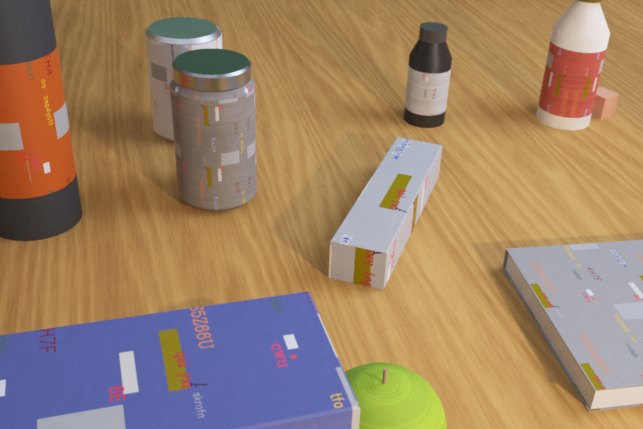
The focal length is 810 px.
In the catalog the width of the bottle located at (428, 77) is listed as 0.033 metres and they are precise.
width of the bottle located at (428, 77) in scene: 0.033 metres.
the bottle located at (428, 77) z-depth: 0.632 metres.
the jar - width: 0.05 metres.
